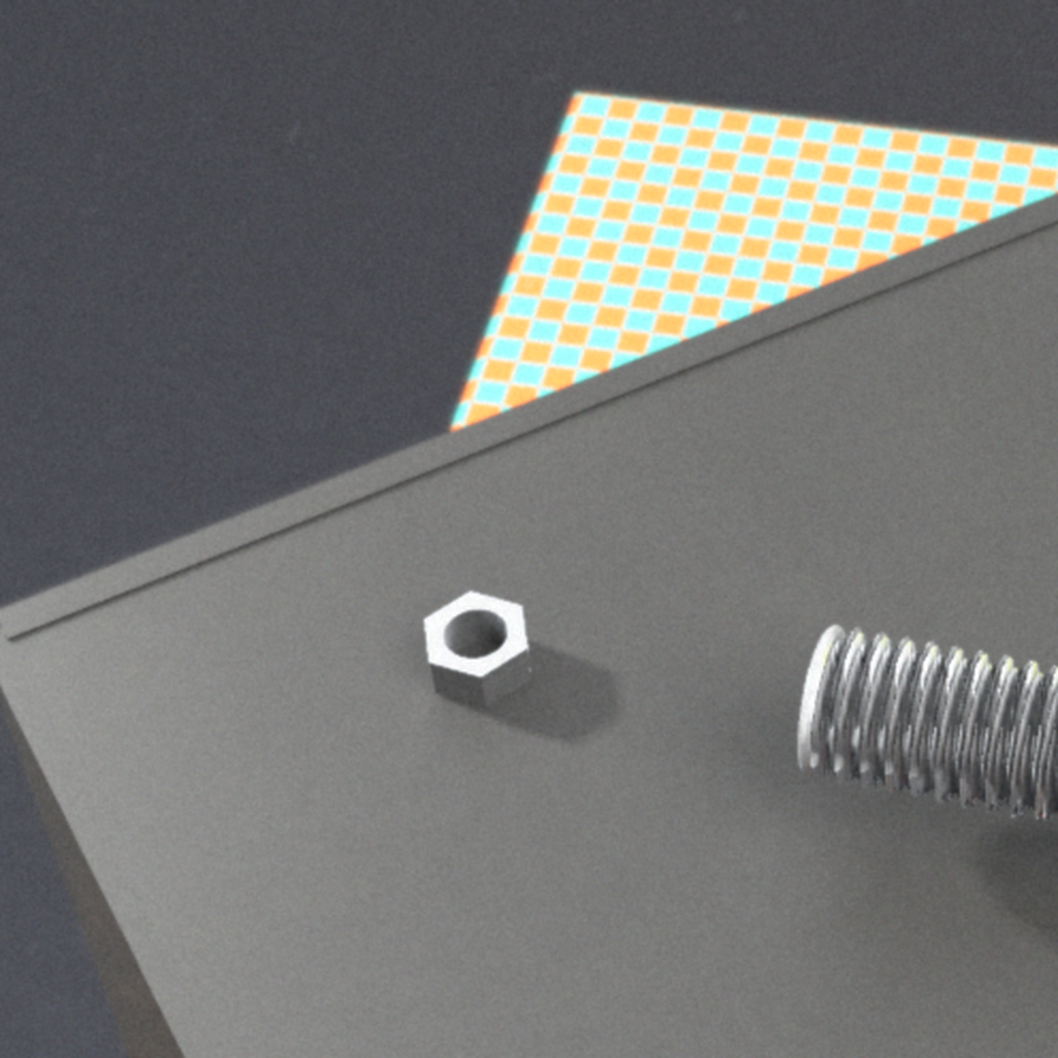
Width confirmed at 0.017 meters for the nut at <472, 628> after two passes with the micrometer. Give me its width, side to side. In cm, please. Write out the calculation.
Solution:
Actual size = 1.7 cm (your figure)
Answer: 1.7 cm
